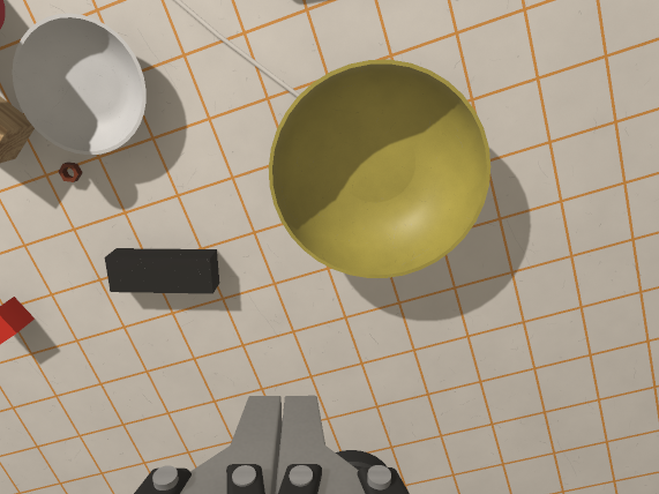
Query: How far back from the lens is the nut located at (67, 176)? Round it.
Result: Seen from the camera, the nut located at (67, 176) lies at a depth of 47 centimetres.
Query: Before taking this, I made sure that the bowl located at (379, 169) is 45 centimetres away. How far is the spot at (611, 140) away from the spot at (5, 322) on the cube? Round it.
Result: The vector from the spot at (5, 322) on the cube to the spot at (611, 140) has a length of 58 centimetres.
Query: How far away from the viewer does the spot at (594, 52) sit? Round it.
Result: The camera is separated from the spot at (594, 52) by 41 centimetres.
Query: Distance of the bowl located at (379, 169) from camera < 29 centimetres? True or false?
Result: False
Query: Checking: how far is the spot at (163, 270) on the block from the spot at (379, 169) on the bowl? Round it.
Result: A straight line from the spot at (163, 270) on the block to the spot at (379, 169) on the bowl would be 22 centimetres long.
